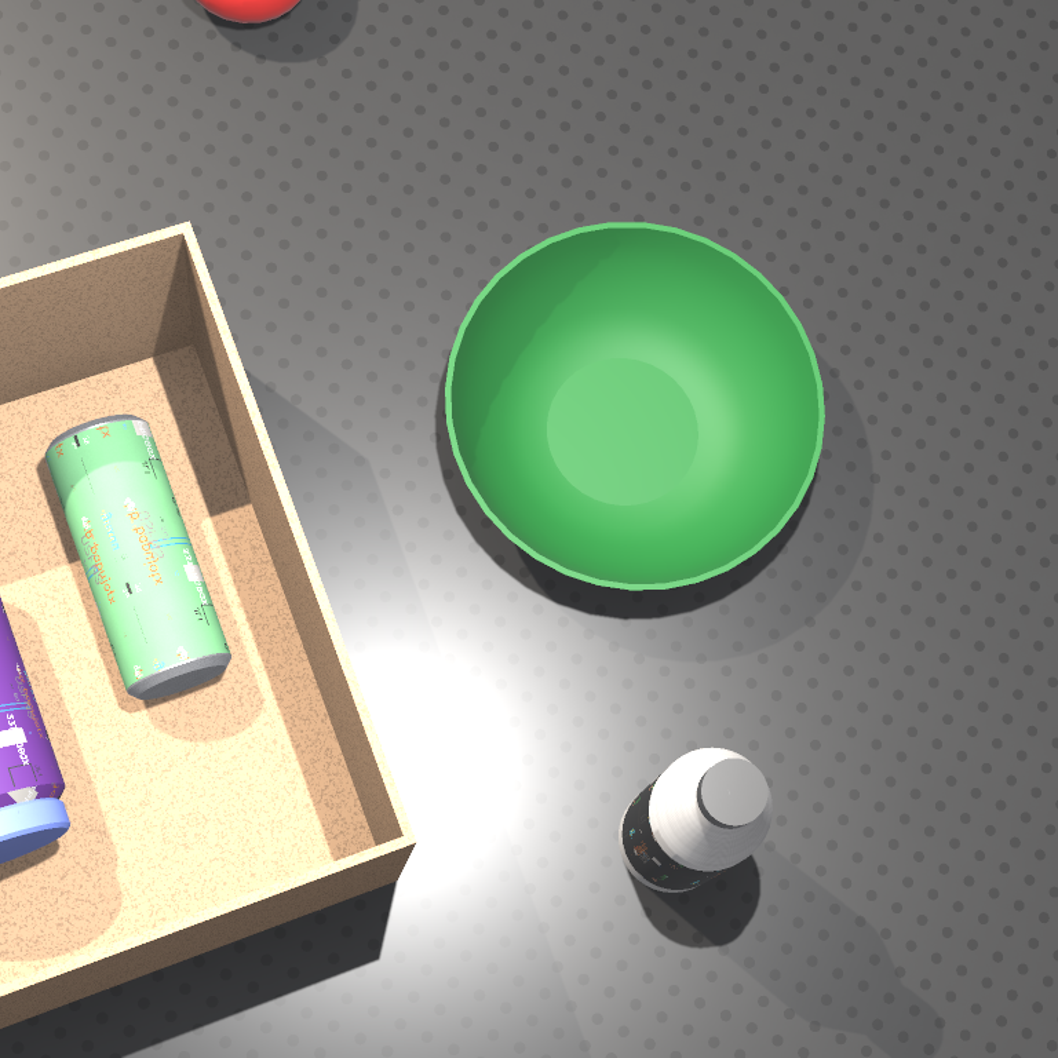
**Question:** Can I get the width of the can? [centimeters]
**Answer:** around 5.2 centimetres

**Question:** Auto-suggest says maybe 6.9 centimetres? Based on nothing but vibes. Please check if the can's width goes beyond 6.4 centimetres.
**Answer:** no

